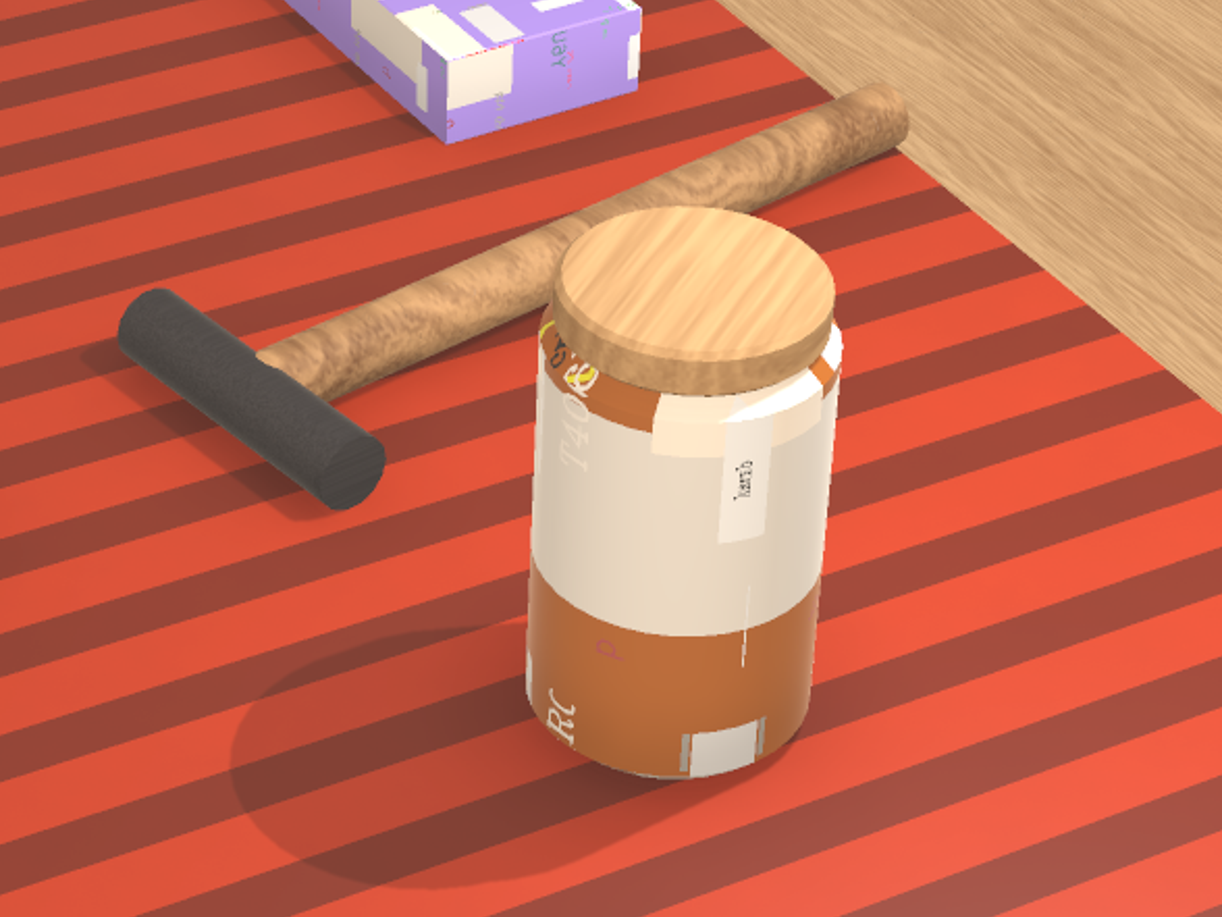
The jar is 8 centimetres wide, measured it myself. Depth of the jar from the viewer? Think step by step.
Real size ≈ 8.0 cm (given)
Edge pixels: (535, 486), (827, 498)
Size in pixels = √((827 − 535)² + (498 − 486)²) = 292 px
Focal length ≈ 3790 px
Distance from the camera = focal length × real size ÷ size in pixels = 3790 × 8.0 ÷ 292 = 103.8 cm
